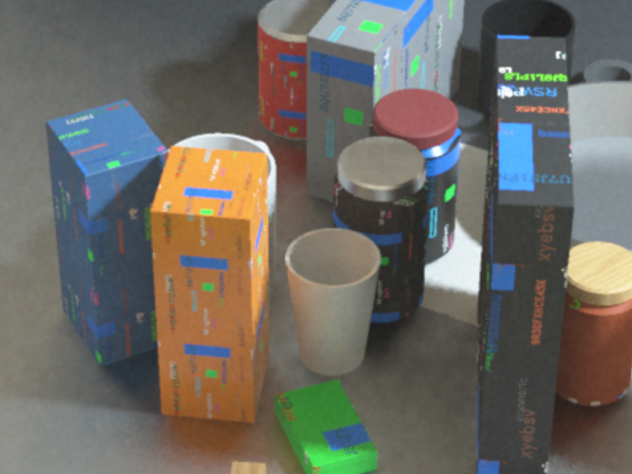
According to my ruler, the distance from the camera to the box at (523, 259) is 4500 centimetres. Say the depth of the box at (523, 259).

4500 centimetres can't be right. It looks like about 140 centimetres.

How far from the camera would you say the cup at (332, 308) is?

157 centimetres

